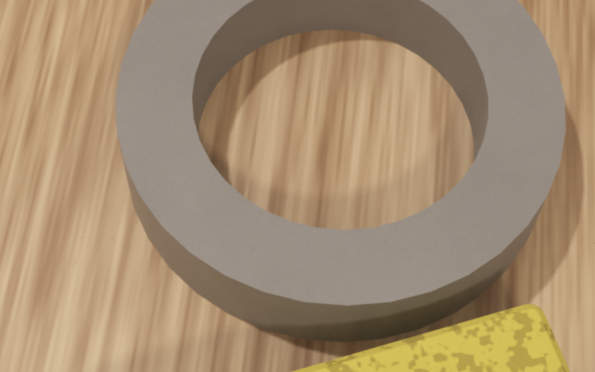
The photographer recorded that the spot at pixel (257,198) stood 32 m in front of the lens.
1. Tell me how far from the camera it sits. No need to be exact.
About 32 cm, going by the photo. Is 32 m a typo?
